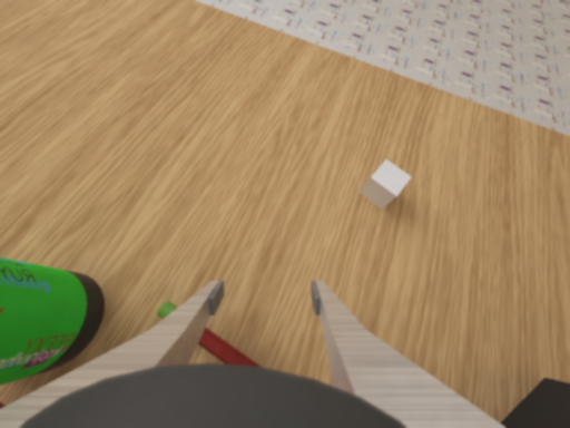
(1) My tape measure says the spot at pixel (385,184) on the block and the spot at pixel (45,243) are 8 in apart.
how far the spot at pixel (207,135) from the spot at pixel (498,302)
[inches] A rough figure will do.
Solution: 9 in.
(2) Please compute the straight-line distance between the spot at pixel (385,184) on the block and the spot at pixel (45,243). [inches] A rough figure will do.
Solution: 8 in.
